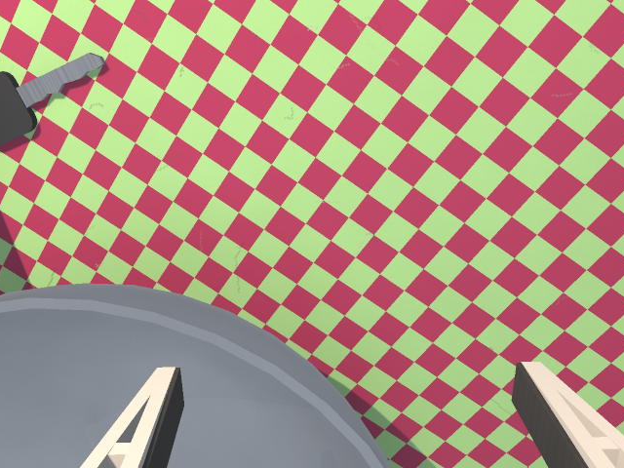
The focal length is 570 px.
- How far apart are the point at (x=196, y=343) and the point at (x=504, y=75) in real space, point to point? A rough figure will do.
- 14 centimeters
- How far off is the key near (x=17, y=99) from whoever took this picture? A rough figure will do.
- 18 centimeters
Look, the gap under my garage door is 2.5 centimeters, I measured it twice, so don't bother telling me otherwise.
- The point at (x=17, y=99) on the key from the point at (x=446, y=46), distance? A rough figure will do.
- 14 centimeters
